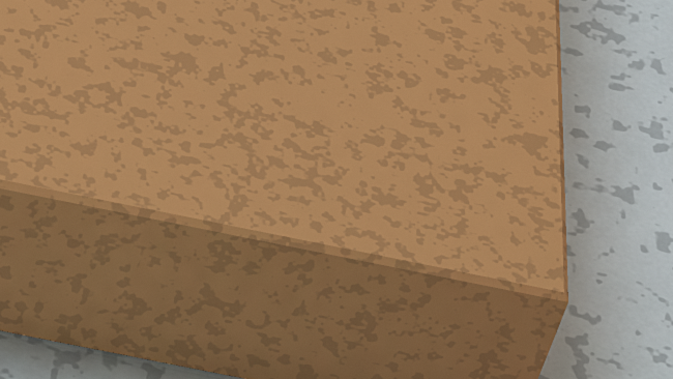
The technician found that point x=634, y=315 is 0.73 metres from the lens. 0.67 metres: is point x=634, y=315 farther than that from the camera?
yes
